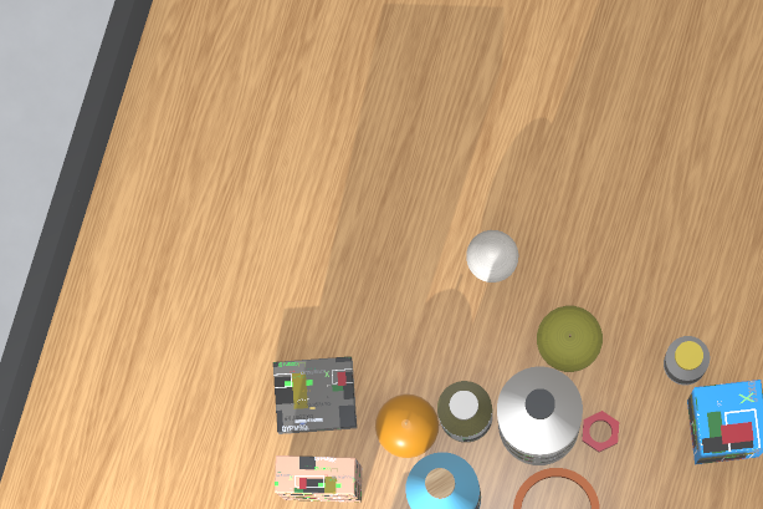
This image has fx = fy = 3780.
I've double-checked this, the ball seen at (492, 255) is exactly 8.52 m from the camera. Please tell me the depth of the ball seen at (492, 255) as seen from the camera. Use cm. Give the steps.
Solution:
Distance from the camera = 852.0 cm (your figure)
Answer: 852.0 cm
